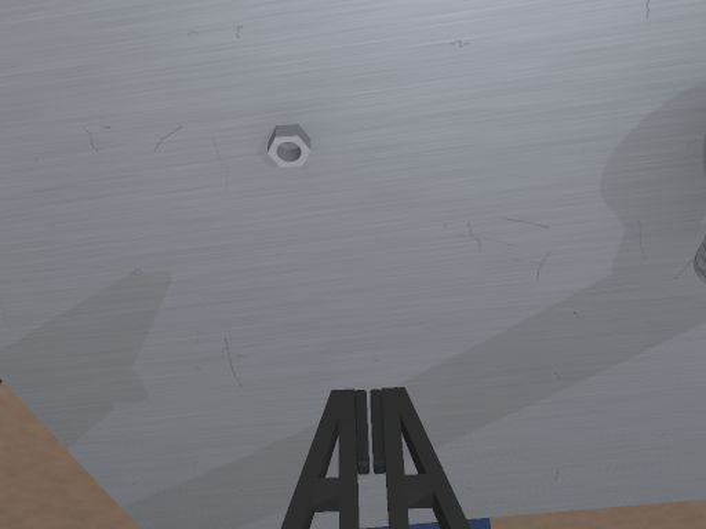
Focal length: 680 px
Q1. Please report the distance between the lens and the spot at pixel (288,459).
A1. 40.4 cm

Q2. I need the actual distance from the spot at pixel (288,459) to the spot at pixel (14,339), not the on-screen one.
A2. 17.1 cm

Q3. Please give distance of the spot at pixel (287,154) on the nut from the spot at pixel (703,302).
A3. 20.3 cm

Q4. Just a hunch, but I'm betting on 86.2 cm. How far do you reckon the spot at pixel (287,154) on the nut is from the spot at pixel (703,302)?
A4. 20.3 cm

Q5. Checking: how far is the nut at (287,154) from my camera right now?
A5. 23.4 cm

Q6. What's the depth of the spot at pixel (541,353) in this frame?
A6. 33.2 cm

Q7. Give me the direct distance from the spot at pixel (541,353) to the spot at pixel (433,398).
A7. 6.3 cm

